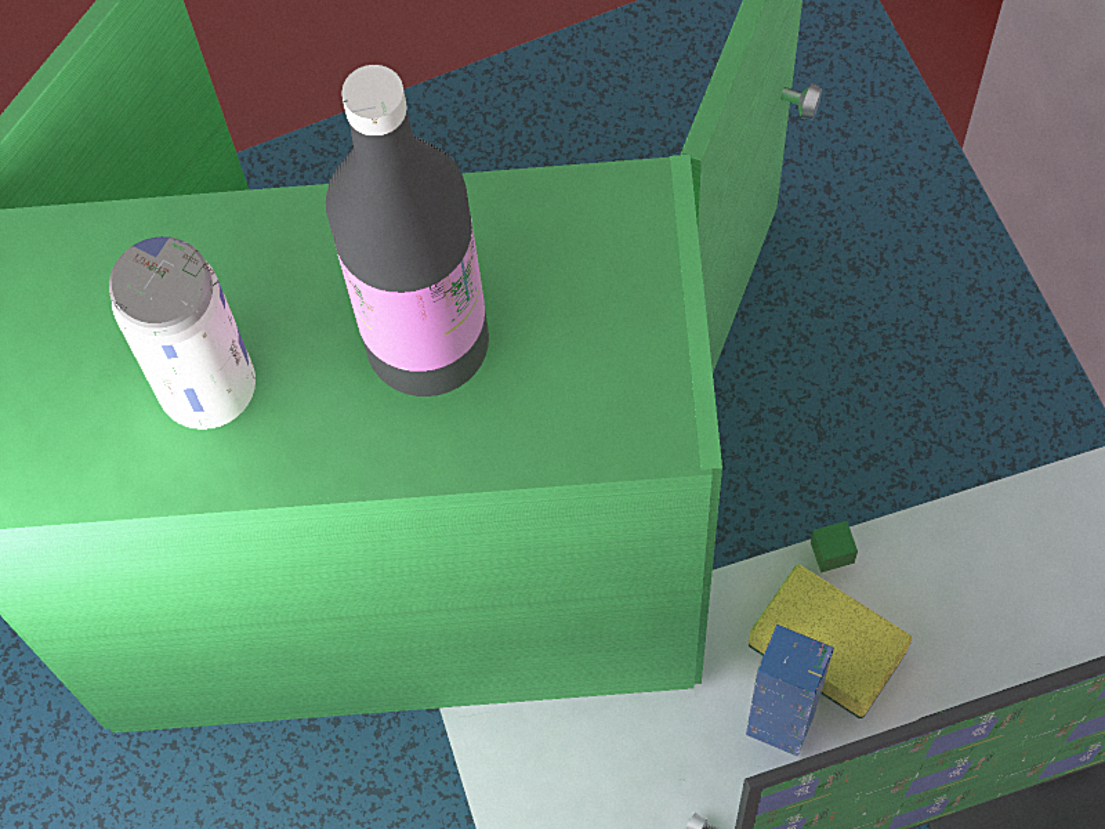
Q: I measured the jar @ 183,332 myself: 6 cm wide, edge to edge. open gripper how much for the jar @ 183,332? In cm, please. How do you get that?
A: Real span = 6.0 cm (given)
No estimate is needed, so the answer is 6.0 cm.
